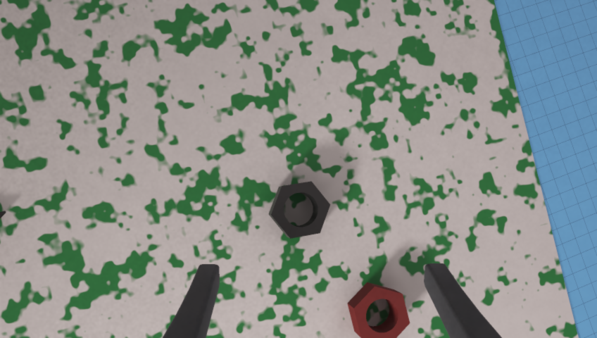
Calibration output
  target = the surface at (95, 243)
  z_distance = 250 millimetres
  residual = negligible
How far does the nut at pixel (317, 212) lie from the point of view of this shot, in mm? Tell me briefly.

255 millimetres from the camera.

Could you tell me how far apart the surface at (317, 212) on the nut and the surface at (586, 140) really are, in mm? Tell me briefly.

163 millimetres

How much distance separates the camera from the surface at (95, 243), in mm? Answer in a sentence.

That's 250 millimetres.

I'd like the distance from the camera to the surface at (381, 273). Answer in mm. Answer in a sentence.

That's 270 millimetres.

